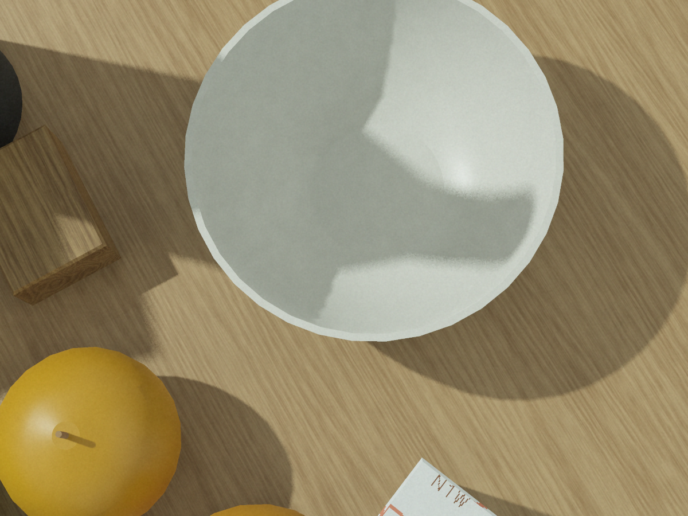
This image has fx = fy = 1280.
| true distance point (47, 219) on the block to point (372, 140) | 147mm |
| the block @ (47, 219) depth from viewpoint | 546mm |
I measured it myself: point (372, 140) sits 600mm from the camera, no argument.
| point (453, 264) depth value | 577mm |
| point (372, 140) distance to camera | 600mm |
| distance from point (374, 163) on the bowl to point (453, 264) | 63mm |
